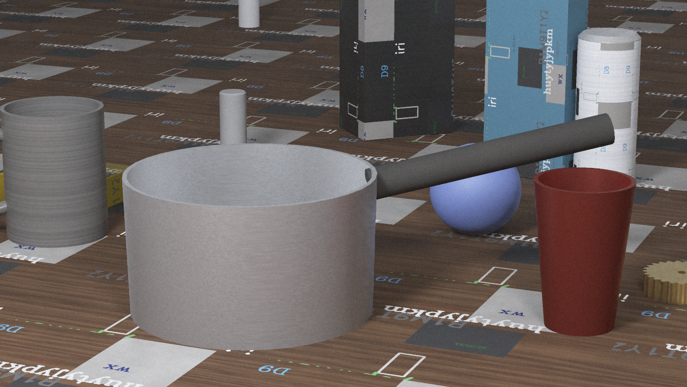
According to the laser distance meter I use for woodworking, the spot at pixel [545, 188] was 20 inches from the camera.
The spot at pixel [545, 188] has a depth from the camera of 20 inches.
